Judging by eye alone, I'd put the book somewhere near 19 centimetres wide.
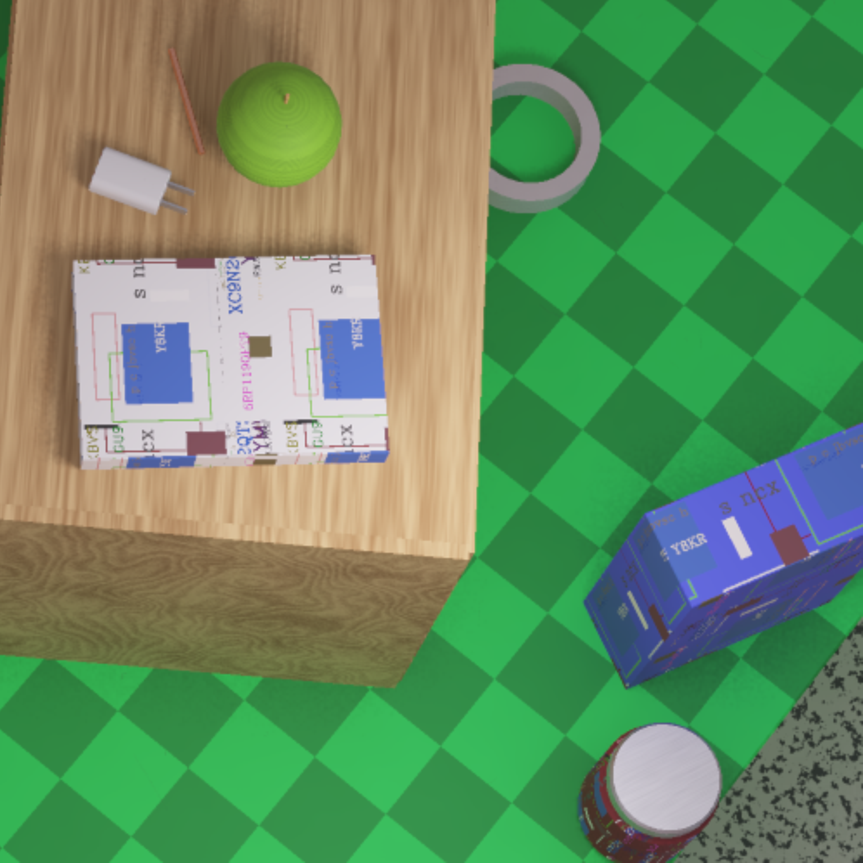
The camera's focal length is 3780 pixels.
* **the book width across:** 13 centimetres
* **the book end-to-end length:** 18 centimetres
